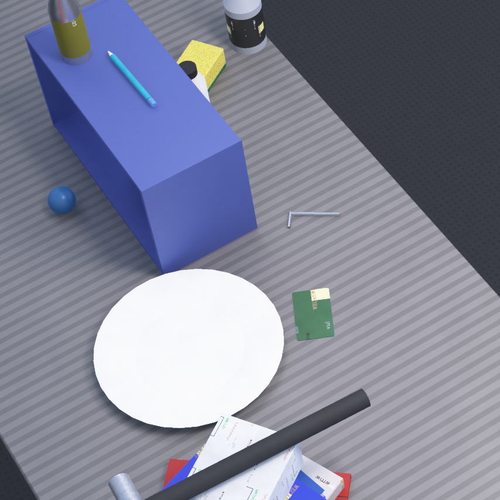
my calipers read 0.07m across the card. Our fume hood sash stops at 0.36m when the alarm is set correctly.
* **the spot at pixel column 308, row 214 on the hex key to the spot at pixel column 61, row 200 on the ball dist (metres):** 0.48
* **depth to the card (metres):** 2.93
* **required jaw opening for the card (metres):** 0.07
